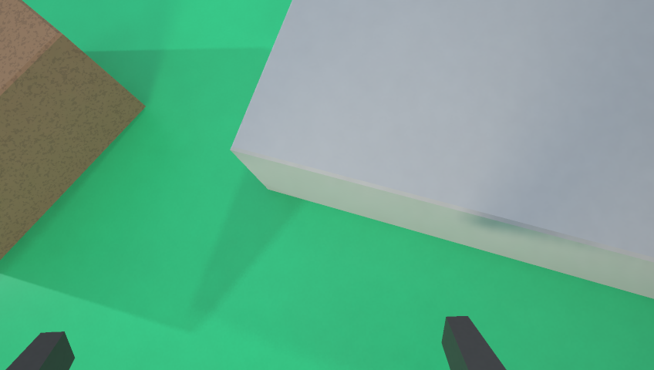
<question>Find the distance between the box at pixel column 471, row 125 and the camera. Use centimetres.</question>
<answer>Around 10.6 centimeters.</answer>
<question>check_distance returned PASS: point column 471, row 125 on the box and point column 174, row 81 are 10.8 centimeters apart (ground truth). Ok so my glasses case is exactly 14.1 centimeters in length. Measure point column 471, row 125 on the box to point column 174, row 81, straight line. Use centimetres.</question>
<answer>10.8 centimeters.</answer>
